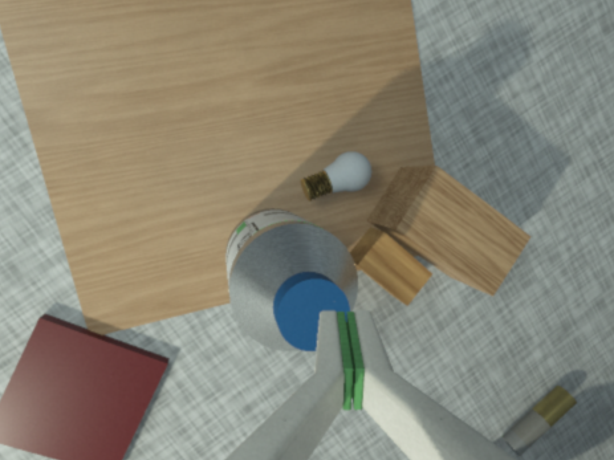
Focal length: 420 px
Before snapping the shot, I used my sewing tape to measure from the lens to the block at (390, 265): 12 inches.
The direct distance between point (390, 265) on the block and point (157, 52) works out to 9 inches.
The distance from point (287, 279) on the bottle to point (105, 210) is 6 inches.
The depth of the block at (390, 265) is 12 inches.
